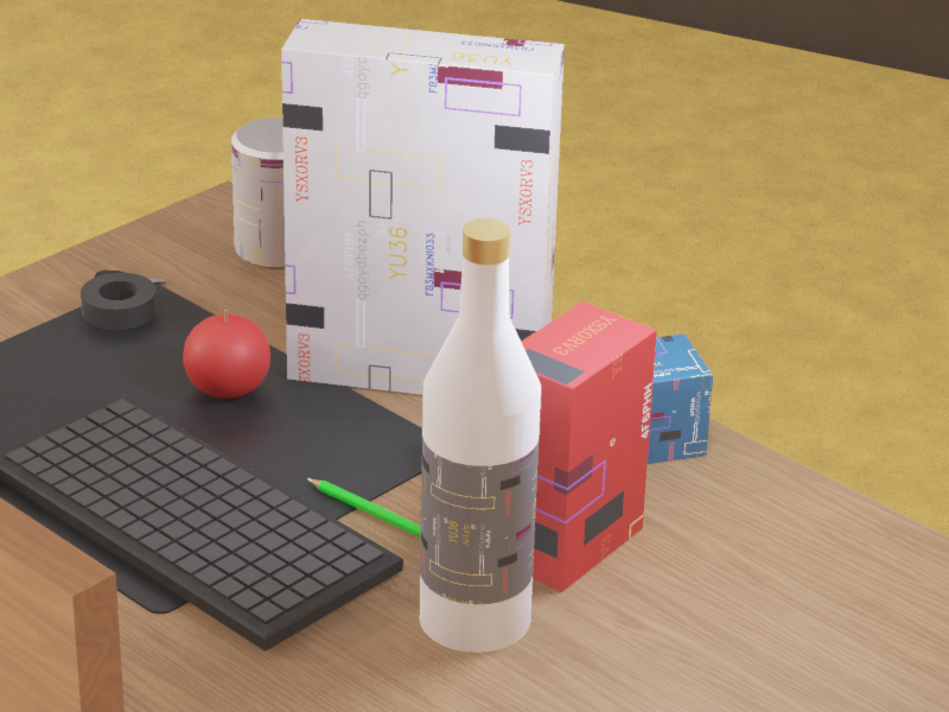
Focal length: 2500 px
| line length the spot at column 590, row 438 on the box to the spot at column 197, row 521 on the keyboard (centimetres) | 29 |
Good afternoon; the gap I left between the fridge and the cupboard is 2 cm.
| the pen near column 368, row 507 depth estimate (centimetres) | 180 |
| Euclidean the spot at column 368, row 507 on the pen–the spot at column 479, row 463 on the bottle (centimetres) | 23 |
